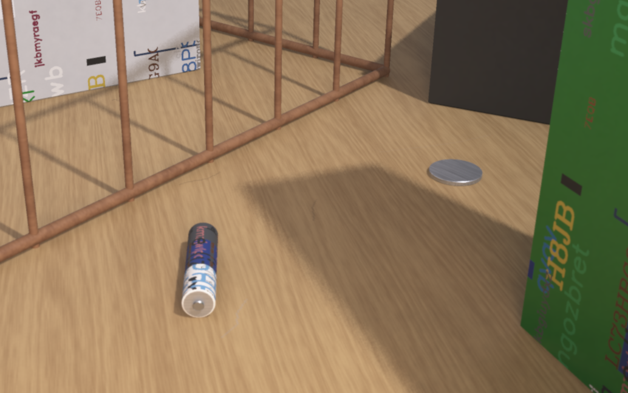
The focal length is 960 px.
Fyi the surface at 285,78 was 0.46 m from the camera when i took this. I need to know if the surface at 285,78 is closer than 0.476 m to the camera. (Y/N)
Y
